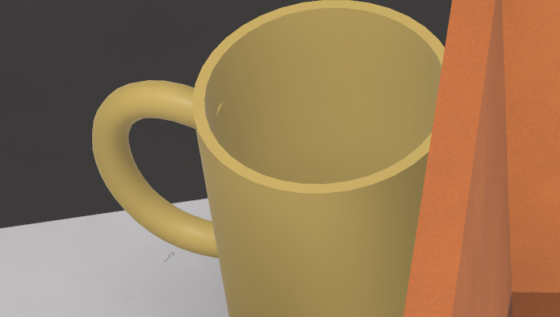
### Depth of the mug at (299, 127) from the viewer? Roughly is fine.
approximately 64 cm

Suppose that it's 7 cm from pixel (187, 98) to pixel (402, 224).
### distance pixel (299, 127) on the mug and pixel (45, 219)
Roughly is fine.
approximately 21 cm

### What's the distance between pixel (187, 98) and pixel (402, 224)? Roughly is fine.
7 cm

